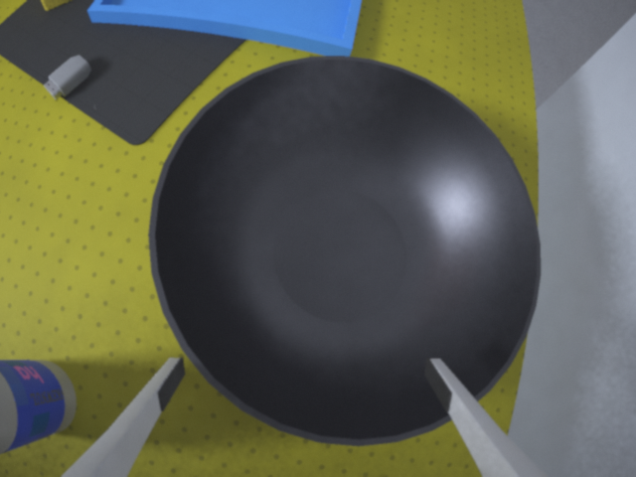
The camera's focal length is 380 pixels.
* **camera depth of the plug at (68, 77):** 216 millimetres
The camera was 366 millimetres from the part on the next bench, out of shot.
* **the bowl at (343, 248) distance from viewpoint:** 224 millimetres
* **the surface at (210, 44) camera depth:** 254 millimetres
